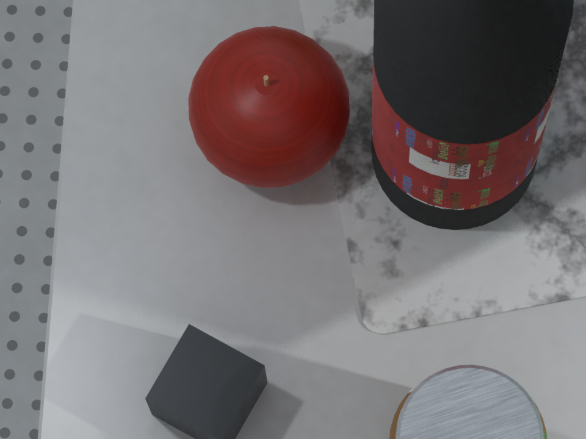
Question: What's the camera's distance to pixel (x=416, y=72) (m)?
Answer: 1.104

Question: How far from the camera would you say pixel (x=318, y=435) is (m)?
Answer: 1.302

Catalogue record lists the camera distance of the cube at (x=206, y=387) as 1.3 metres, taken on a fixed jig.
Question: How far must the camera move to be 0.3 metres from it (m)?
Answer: 1

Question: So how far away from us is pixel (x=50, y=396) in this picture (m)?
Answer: 1.347

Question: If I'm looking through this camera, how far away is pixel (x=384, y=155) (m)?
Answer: 1.306

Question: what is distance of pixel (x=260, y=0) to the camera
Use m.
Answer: 1.403

